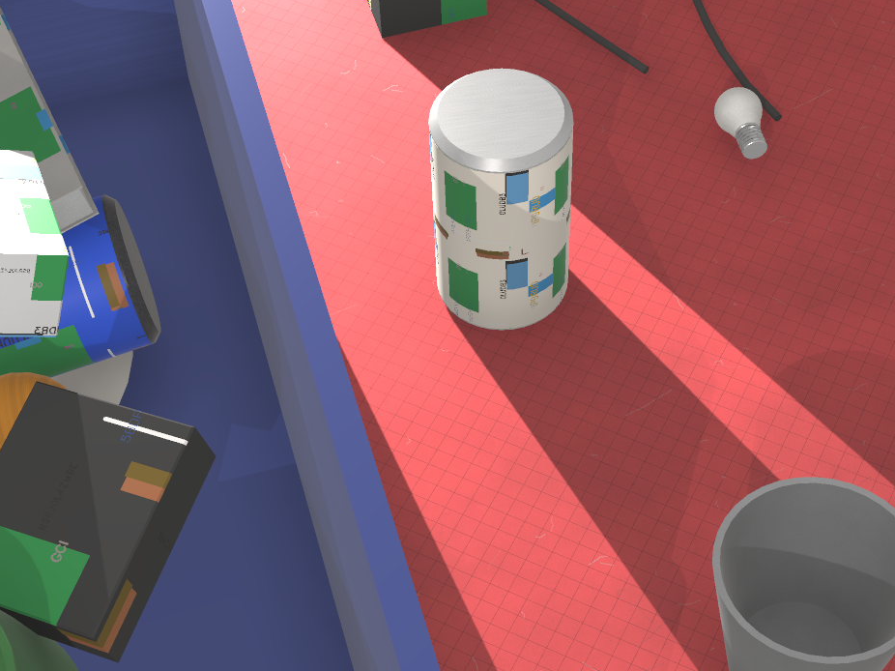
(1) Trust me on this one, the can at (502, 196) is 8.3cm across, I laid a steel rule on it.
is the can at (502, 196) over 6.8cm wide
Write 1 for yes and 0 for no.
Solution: 1
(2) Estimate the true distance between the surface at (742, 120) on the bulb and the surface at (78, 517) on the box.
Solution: 59cm
